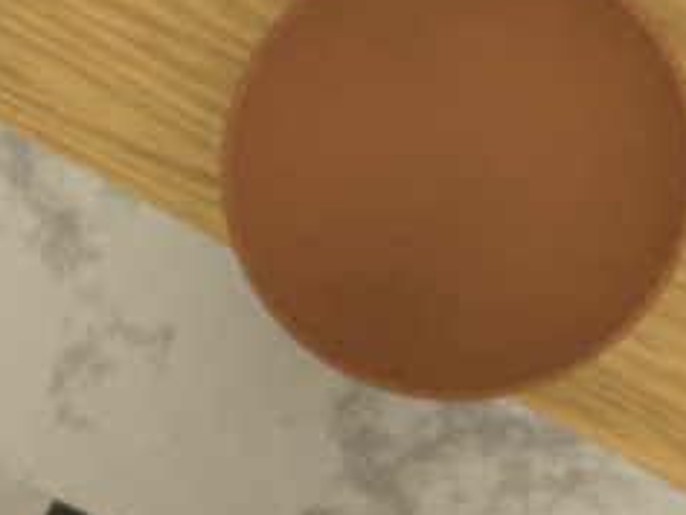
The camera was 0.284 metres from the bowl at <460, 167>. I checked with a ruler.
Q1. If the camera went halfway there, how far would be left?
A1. 0.142 metres

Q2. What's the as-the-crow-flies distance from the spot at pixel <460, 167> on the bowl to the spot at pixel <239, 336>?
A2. 0.073 metres

